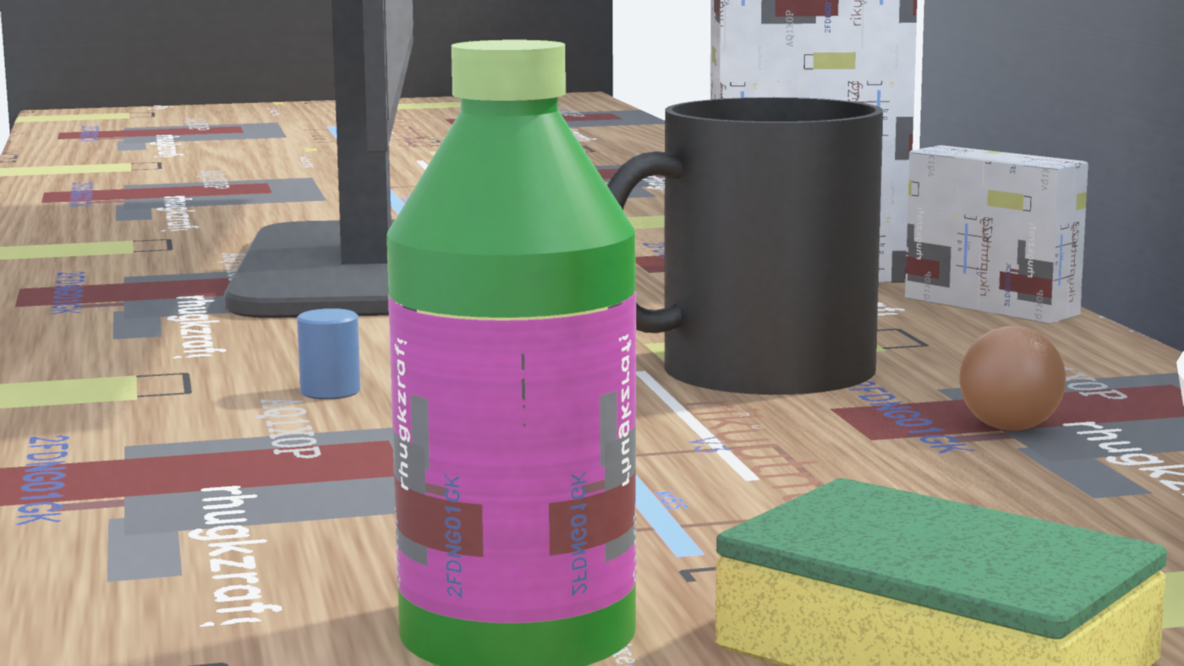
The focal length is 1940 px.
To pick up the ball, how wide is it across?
About 3.9 centimeters
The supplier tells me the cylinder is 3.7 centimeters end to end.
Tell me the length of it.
3.7 centimeters
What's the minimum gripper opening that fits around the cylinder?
About 2.4 centimeters
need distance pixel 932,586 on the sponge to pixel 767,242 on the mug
About 31 centimeters
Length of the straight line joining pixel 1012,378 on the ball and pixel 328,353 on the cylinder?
About 27.2 centimeters
